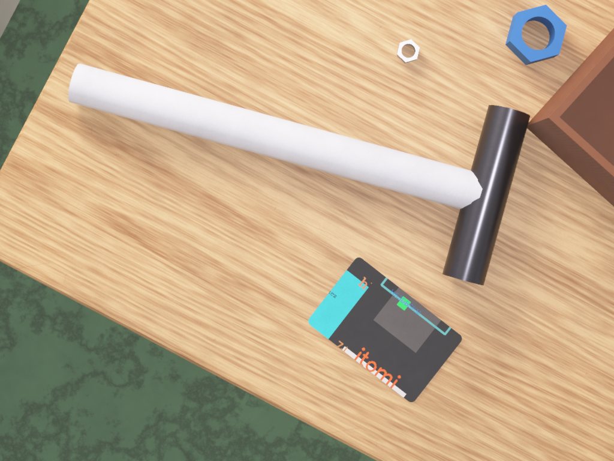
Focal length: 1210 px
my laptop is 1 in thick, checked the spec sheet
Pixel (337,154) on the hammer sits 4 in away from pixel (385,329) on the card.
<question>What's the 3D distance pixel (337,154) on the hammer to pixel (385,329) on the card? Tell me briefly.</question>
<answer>I'll go with the given 4 in.</answer>
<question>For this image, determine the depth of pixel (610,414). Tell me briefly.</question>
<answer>26 in from the camera.</answer>
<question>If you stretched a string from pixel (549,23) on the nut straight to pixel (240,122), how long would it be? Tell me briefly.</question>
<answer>I get 7 in.</answer>
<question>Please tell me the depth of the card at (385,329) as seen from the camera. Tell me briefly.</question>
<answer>26 in from the camera.</answer>
